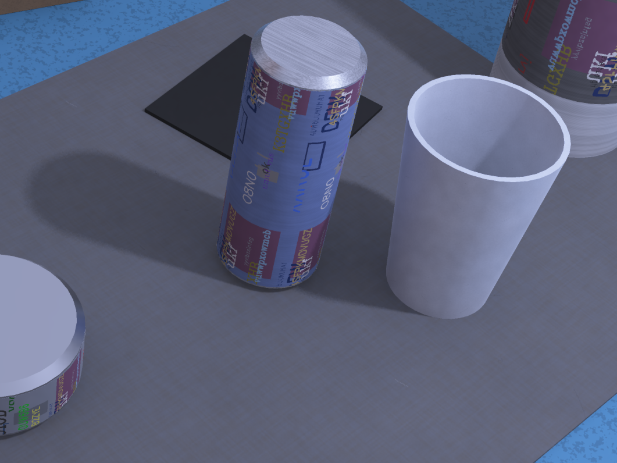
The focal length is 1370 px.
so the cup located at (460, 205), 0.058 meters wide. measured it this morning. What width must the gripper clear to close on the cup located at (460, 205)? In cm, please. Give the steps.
Physical size ≈ 5.8 cm (your figure)
There's nothing to calculate: the width is 5.8 cm.
